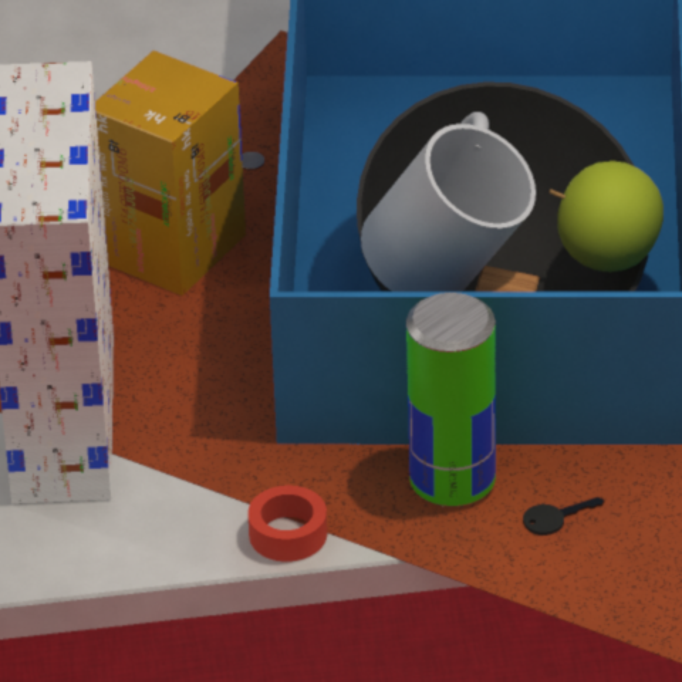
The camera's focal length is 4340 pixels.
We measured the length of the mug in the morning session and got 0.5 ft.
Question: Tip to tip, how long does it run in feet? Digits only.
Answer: 0.5

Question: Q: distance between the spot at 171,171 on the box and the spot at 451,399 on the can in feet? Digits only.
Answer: 1.2

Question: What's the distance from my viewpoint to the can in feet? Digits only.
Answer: 11.2

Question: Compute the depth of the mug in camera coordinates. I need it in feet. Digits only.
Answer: 11.3

